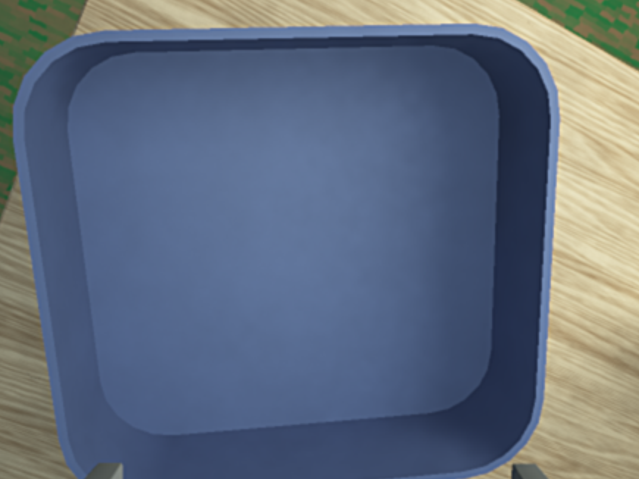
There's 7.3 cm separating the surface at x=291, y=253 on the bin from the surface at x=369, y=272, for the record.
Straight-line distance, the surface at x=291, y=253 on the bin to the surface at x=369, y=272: 7.3 cm.
